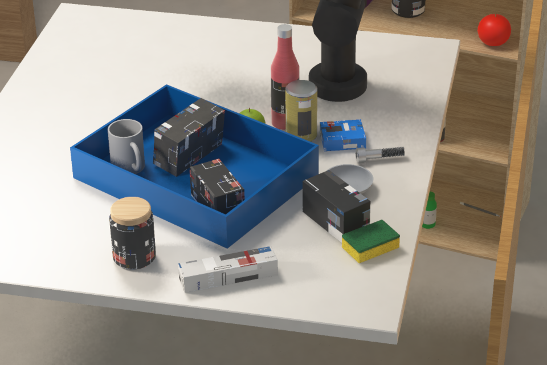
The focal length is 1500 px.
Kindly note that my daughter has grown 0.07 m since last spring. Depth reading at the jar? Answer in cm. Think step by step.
Real size: about 8.0 cm
Opposite edges: (111, 234), (154, 231)
Apparent size = sqrt((154 - 111)^2 + (234 - 231)^2) = 43 px
Depth = focal length * real size / apparent size = 1500 * 8.0 / 43 = 279.1 cm
